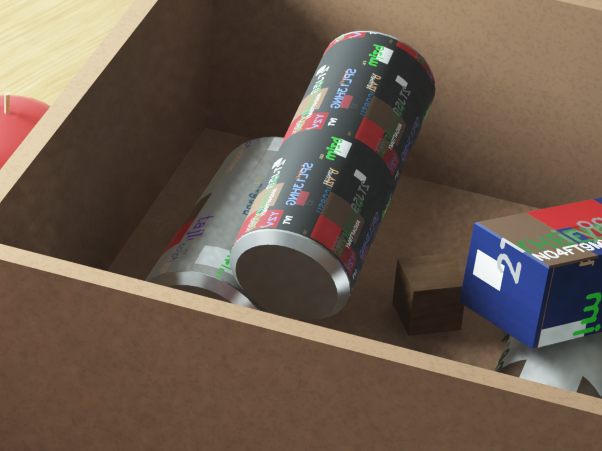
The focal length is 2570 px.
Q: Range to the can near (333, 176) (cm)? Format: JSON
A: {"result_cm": 107.4}
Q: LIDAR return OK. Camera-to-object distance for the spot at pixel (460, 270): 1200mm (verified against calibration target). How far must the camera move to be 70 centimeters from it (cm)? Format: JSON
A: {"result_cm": 50}
